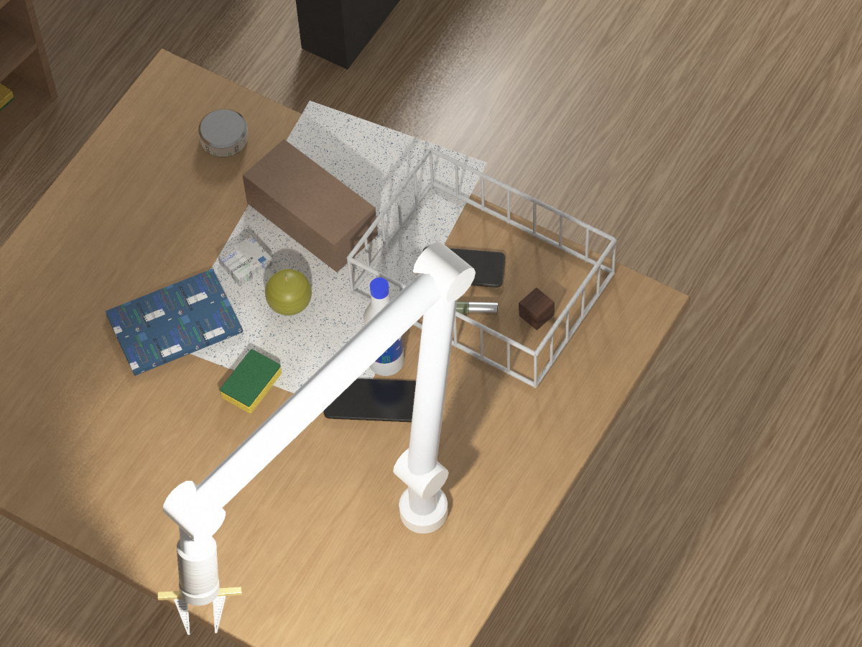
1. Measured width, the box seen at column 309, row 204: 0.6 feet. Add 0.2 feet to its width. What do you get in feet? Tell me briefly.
It works out to 0.8 feet.
